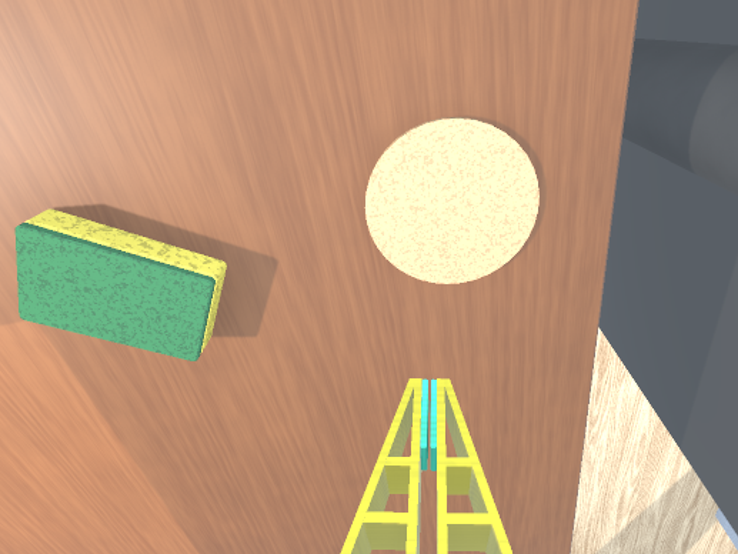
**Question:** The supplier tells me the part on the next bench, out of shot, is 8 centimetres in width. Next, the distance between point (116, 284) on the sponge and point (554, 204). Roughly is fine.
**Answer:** It's about 26 centimetres.

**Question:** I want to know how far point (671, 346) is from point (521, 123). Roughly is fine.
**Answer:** Around 50 centimetres, point to point.

